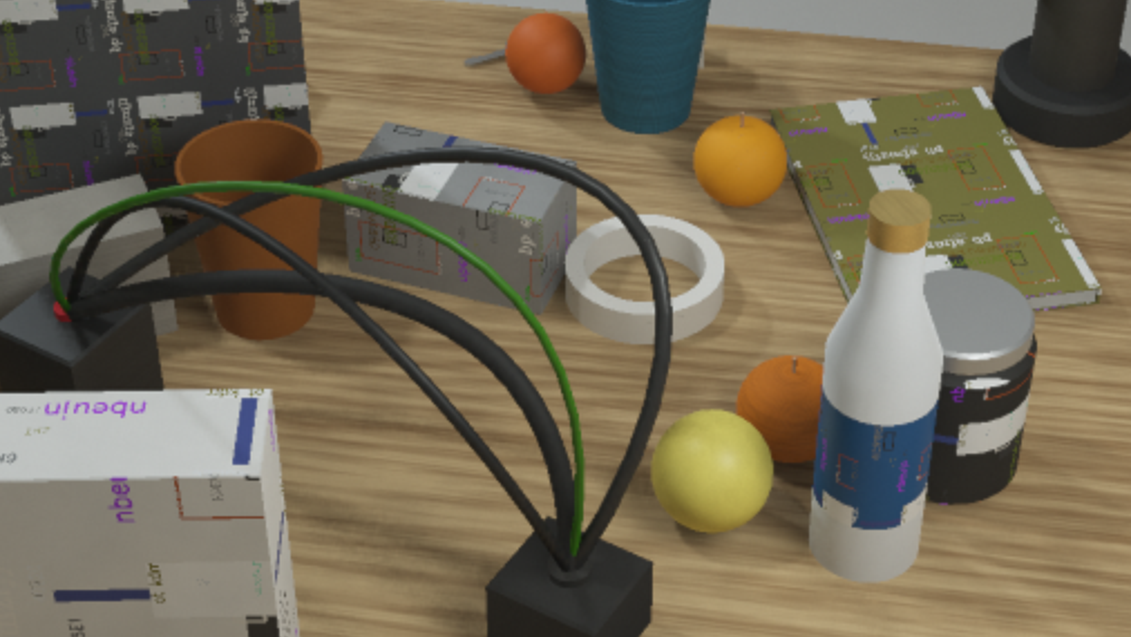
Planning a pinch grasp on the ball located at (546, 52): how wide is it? 5.4 cm
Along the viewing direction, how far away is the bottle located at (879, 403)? 109.9 cm
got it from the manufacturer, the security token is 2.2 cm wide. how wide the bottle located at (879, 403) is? 5.8 cm
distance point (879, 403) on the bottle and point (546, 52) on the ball 48.9 cm
